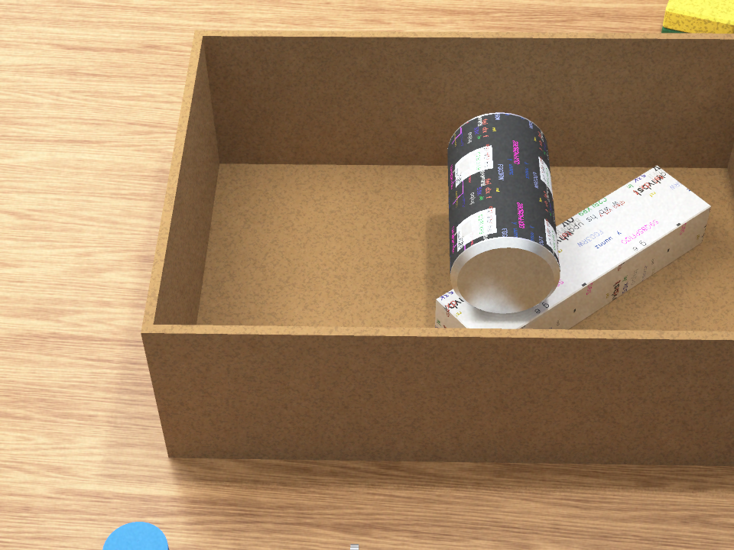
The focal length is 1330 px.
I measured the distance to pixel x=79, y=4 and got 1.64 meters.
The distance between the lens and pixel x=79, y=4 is 1.64 meters.
